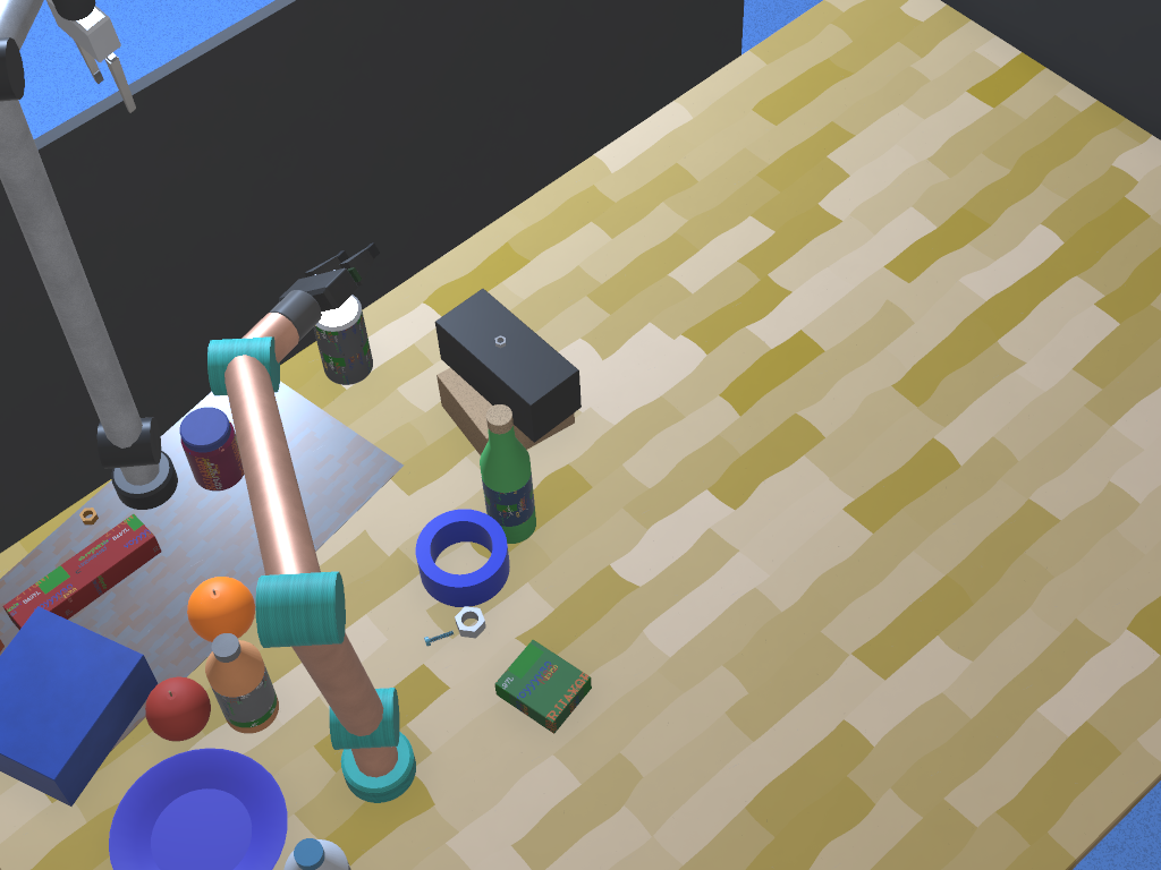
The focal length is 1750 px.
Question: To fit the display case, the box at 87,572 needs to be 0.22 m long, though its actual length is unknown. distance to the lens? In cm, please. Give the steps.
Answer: Actual size ≈ 19.1 cm
Edge pixels: (16, 625), (150, 531)
Size in pixels = √((150 − 16)² + (625 − 531)²) = 164 px
Distance from the camera = focal length × actual size ÷ size in pixels = 1750 × 19.1 ÷ 164 = 203.8 cm
